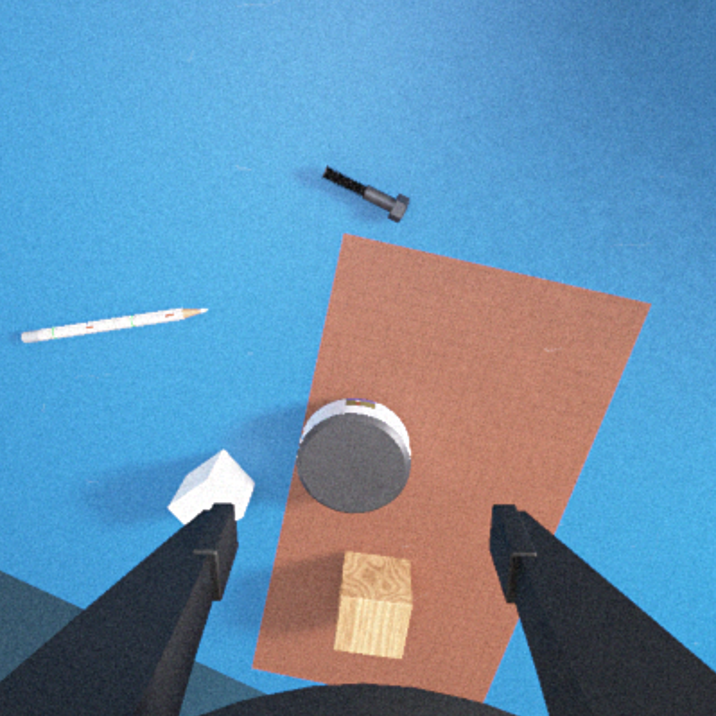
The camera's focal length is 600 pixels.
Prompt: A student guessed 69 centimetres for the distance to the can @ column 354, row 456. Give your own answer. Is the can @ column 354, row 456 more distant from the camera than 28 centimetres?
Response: Yes.

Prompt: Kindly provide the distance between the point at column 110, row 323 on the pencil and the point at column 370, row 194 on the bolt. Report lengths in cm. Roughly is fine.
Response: 21 centimetres.

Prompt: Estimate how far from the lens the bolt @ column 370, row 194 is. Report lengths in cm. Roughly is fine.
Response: 39 centimetres.

